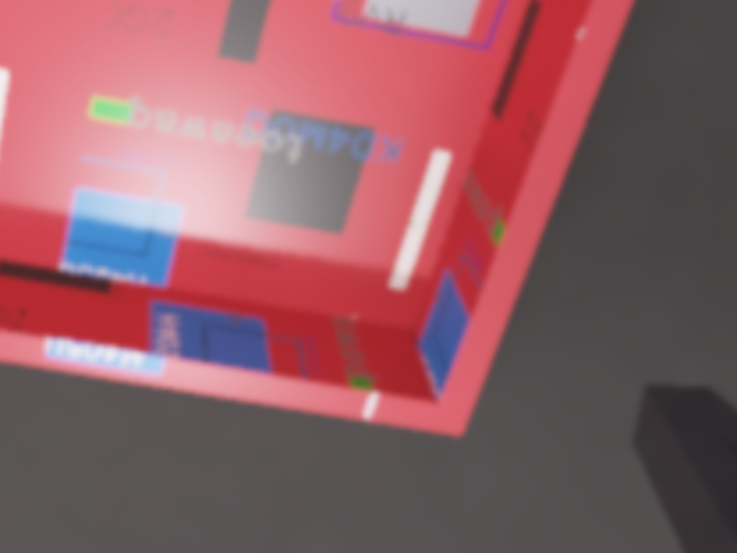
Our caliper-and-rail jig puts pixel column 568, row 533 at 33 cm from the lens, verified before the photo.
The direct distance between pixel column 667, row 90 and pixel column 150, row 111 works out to 12 cm.
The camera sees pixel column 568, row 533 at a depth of 33 cm.
